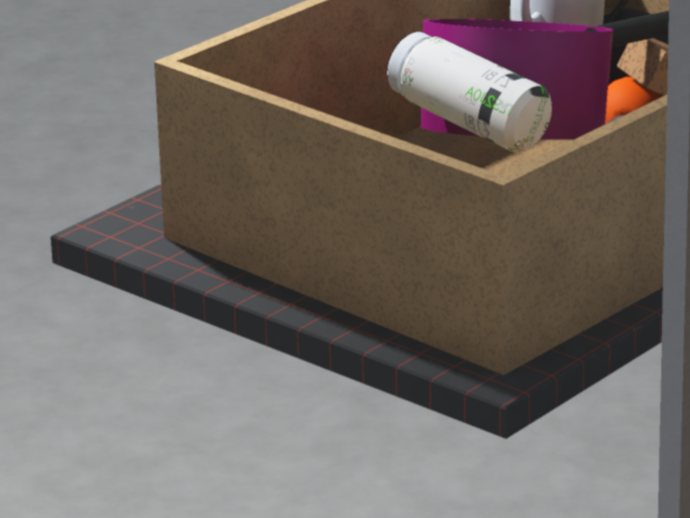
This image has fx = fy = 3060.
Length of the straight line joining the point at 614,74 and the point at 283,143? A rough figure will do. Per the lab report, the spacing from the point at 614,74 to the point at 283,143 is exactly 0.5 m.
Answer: 0.5 m
